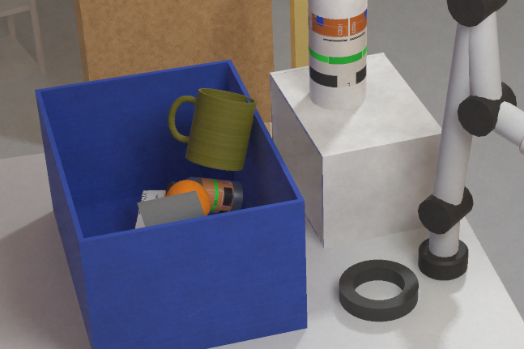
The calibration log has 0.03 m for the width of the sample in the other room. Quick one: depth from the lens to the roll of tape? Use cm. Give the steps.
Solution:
Real span ≈ 11.4 cm
Opposite edges: (338, 290), (418, 290)
Apparent span = 418 − 338 = 80 px
Focal length ≈ 1430 px
Depth = focal length × real span / apparent span = 1430 × 11.4 / 80 = 203.8 cm
